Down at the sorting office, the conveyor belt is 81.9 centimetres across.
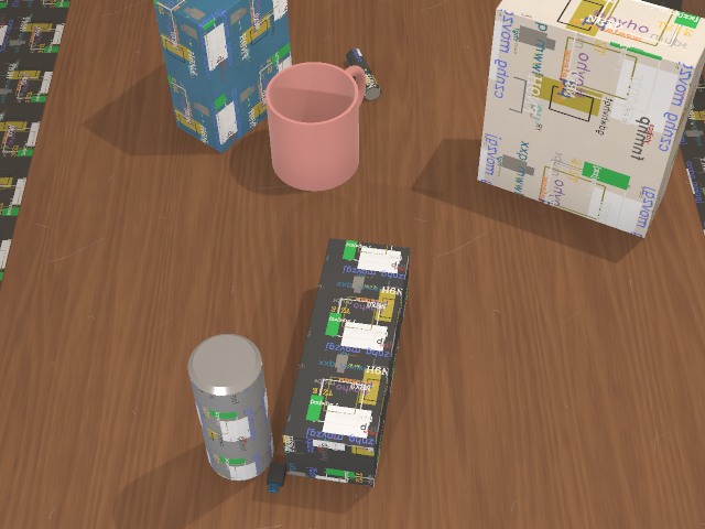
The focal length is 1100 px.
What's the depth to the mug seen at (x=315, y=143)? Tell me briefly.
The mug seen at (x=315, y=143) has a depth from the camera of 101.9 centimetres.
